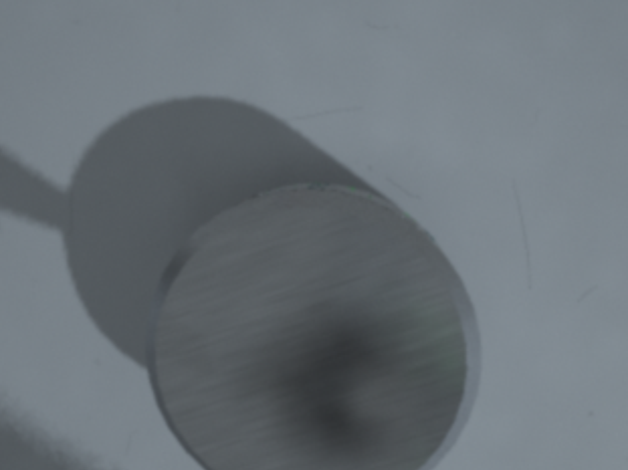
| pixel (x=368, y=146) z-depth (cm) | 18.6 |
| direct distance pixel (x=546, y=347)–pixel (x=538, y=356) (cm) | 0.3 |
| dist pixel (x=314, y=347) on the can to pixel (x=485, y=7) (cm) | 10 |
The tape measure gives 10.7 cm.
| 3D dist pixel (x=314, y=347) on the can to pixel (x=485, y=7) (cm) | 10.7 |
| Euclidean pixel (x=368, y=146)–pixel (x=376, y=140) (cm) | 0.3 |
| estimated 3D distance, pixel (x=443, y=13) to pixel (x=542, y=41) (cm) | 2.9 |
